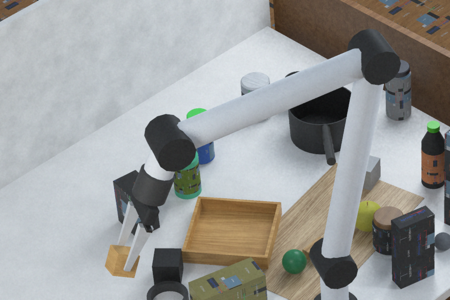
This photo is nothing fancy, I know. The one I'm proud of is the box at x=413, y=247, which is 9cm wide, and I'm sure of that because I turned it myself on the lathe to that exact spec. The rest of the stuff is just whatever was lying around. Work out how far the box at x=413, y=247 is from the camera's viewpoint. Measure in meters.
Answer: roughly 3.58 meters
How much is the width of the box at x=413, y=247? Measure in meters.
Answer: 0.09 meters
